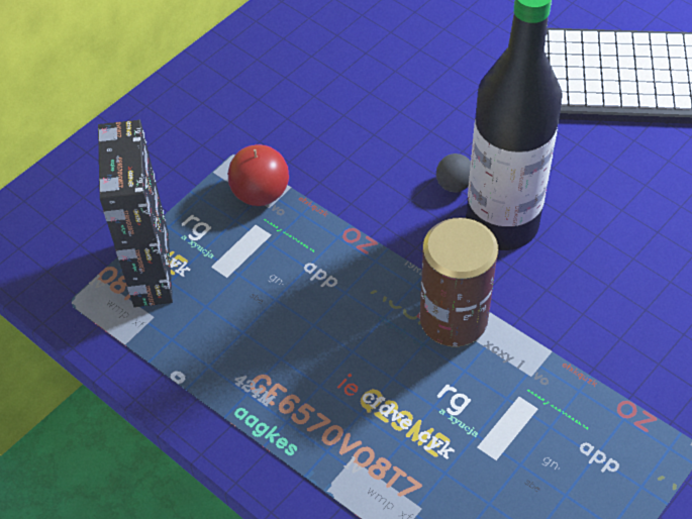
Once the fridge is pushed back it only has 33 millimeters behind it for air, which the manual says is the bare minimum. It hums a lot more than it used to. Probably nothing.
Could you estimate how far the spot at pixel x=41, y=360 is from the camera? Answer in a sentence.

The spot at pixel x=41, y=360 has a depth from the camera of 1751 millimeters.

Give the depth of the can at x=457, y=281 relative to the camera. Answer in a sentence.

Seen from the camera, the can at x=457, y=281 lies at a depth of 1046 millimeters.

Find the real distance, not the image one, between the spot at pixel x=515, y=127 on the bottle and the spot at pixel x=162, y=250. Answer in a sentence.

As the crow flies, the spot at pixel x=515, y=127 on the bottle to the spot at pixel x=162, y=250 is 349 millimeters.

